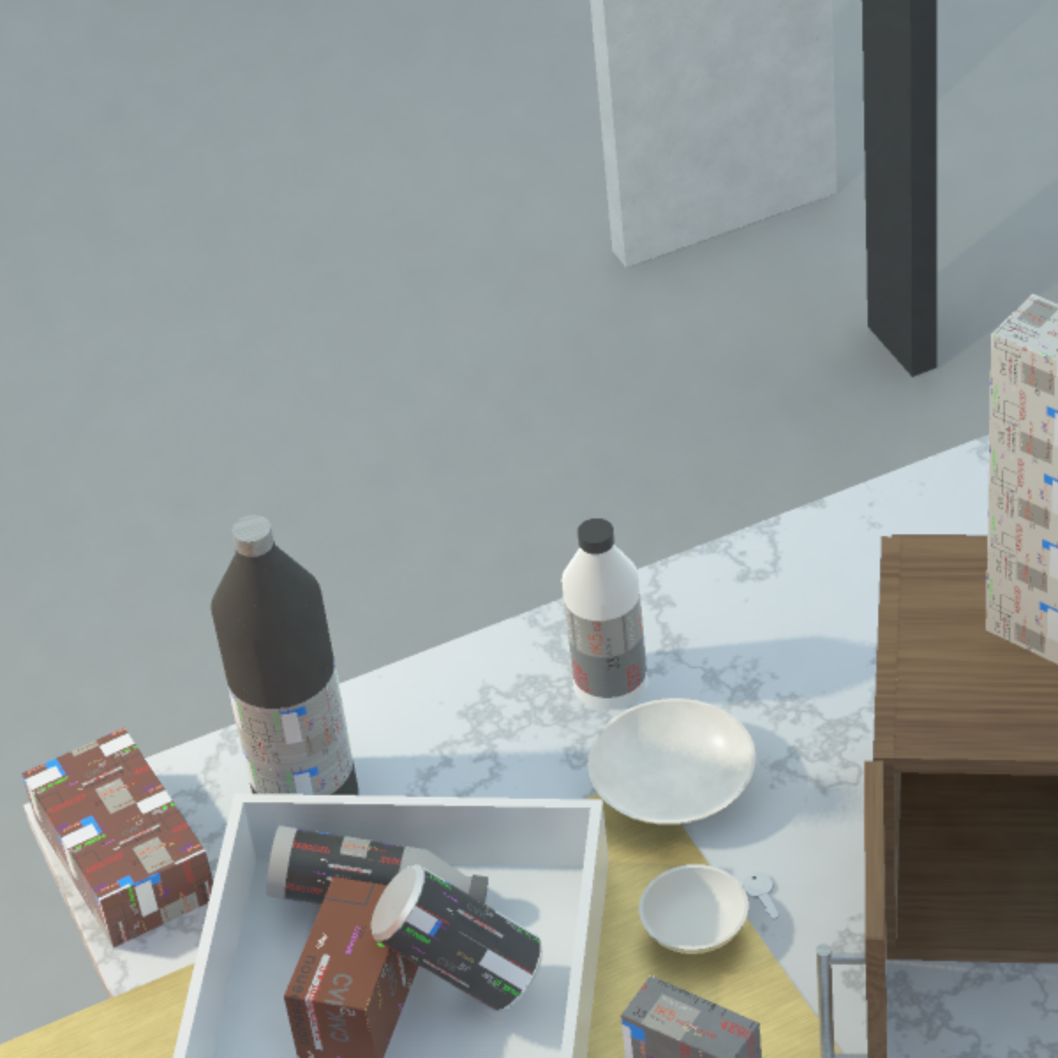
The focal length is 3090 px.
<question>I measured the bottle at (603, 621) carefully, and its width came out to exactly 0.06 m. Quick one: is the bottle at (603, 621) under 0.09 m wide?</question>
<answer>Yes.</answer>
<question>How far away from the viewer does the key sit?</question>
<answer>Approximately 2.41 m.</answer>
